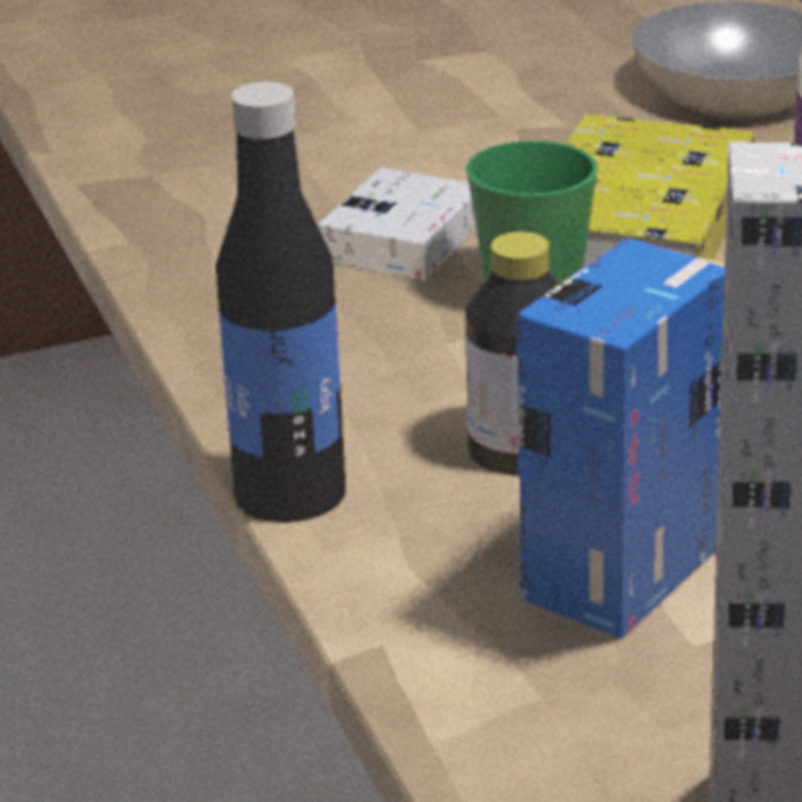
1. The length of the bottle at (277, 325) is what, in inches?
9.3
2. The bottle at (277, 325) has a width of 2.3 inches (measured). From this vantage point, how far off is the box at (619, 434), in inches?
44.3
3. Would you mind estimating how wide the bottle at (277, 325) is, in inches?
2.3
